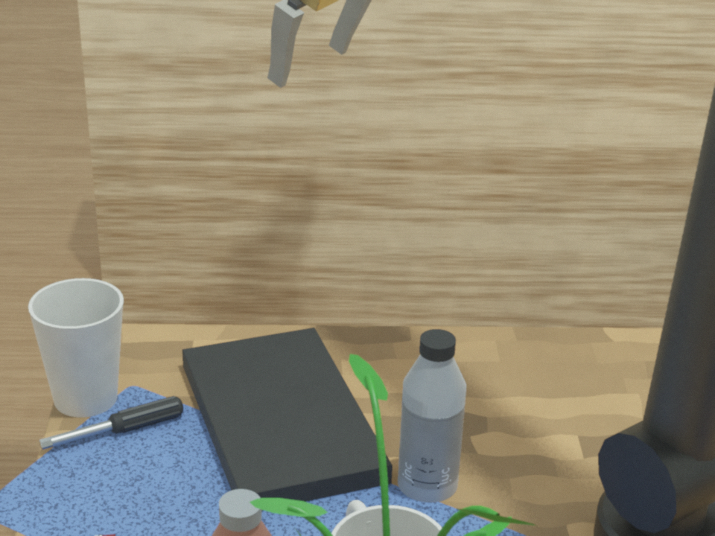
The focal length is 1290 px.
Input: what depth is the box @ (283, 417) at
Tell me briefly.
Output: Estimated at 1189 millimeters.
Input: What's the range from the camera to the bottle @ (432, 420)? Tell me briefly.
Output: The depth is 1081 millimeters.
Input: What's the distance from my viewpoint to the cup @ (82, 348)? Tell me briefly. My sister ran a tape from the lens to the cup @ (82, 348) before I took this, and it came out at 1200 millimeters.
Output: The depth is 1200 millimeters.
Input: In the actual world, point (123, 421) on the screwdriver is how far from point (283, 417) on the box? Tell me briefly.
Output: I get 152 millimeters.
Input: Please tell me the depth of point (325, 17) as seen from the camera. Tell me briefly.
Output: Depth: 1460 millimeters.
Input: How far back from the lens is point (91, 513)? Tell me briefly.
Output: 1135 millimeters from the camera.
